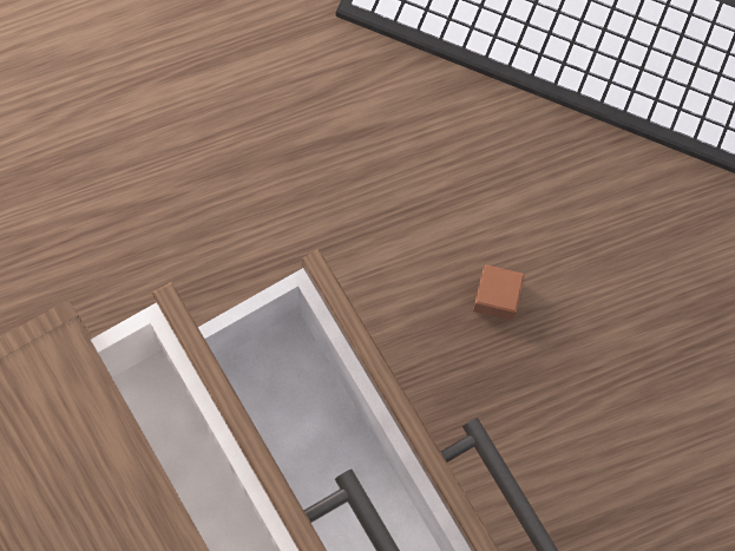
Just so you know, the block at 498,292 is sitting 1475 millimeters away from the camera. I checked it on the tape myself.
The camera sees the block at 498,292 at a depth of 1475 millimeters.
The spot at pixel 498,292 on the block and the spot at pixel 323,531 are 325 millimeters apart.
